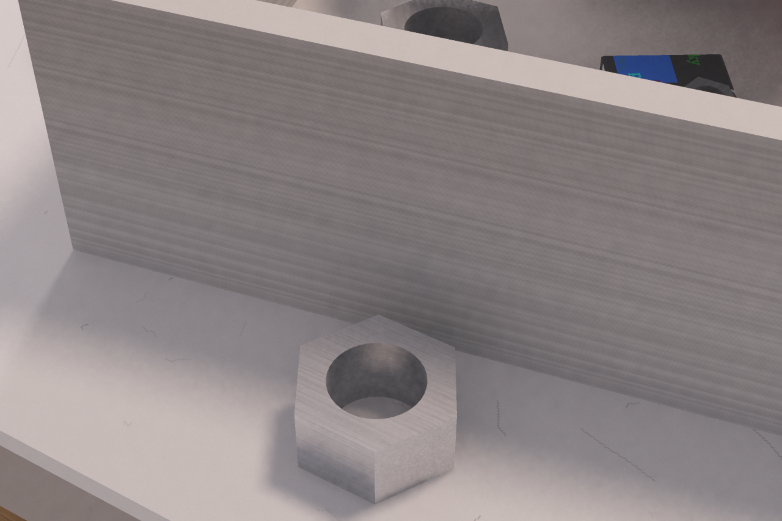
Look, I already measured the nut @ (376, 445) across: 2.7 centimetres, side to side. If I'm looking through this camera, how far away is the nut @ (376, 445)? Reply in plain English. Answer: Depth: 21.7 centimetres.
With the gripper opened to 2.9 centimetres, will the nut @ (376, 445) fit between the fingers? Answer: yes
